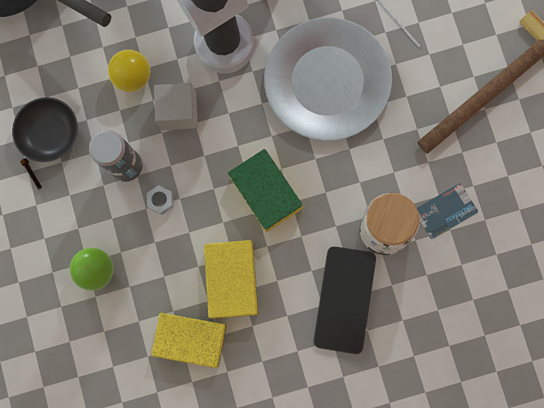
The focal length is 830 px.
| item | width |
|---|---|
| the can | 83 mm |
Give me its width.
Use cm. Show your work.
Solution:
Actual size ≈ 8.3 cm (from the question)
There's nothing to calculate: the width is 8.3 cm.
